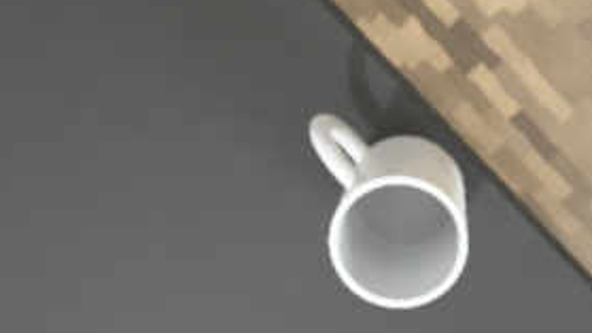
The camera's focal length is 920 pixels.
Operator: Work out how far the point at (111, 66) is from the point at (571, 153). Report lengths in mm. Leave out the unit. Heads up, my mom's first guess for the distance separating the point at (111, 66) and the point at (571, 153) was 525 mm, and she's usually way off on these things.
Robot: 732
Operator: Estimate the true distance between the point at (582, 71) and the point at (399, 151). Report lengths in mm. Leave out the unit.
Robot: 680
